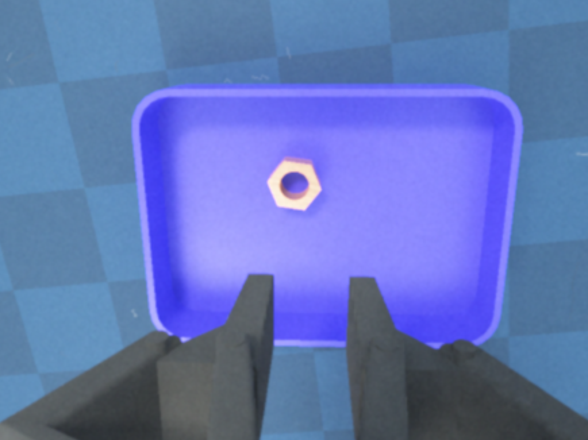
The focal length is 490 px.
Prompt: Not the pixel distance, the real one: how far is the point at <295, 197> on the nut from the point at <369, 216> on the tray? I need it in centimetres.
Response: approx. 3.4 cm

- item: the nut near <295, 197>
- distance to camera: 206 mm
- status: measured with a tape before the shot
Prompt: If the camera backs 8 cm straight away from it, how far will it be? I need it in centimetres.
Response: 28.6 cm

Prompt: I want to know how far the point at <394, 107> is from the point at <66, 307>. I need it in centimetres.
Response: approx. 18 cm

